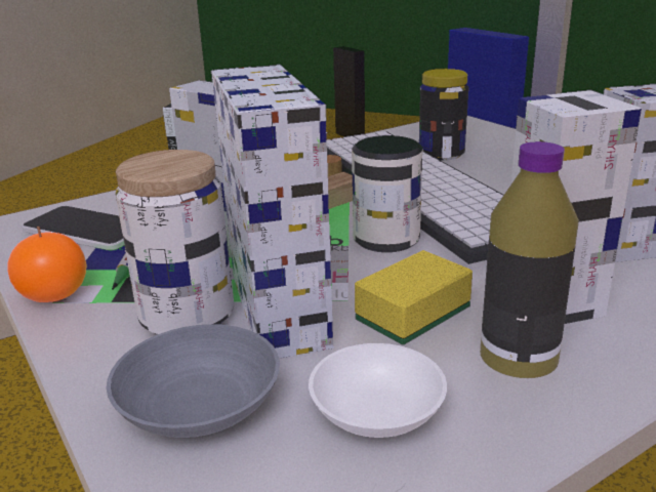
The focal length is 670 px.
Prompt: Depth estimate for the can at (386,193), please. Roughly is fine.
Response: About 0.69 m.

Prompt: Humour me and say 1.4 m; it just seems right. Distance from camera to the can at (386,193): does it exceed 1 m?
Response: No.

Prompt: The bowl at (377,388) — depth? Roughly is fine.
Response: About 0.5 m.

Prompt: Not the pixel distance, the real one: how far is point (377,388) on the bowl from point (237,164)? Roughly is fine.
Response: About 0.2 m.

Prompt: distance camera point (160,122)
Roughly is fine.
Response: About 4.18 m.

